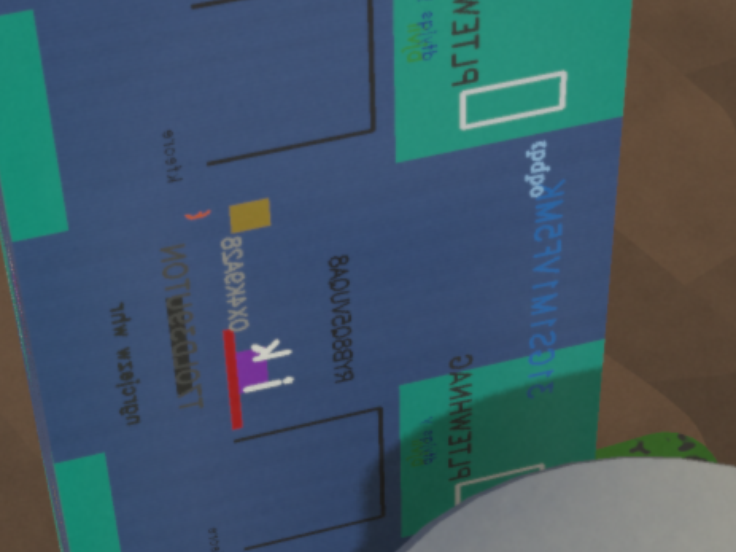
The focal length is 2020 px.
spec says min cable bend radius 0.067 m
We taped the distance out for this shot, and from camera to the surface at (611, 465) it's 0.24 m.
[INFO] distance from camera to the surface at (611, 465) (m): 0.24
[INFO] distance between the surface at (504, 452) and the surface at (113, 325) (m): 0.06
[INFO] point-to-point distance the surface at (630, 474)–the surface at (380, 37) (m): 0.06
